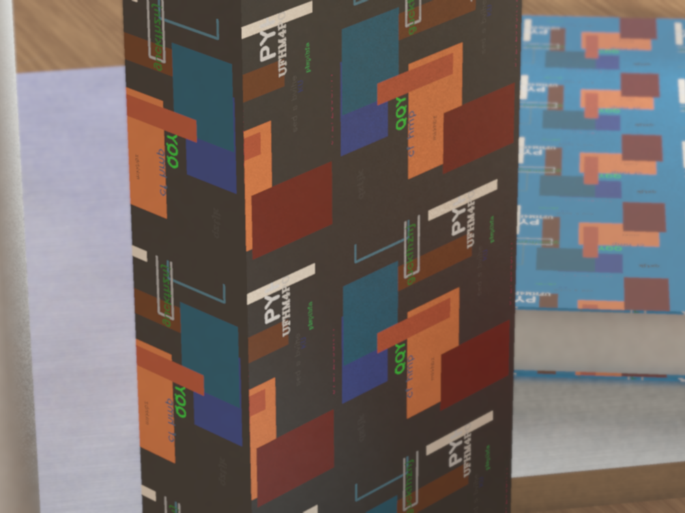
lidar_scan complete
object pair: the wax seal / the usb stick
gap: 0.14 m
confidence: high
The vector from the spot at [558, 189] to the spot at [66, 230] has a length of 0.15 m.
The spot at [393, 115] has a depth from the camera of 0.67 m.
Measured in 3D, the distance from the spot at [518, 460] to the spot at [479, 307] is 0.1 m.
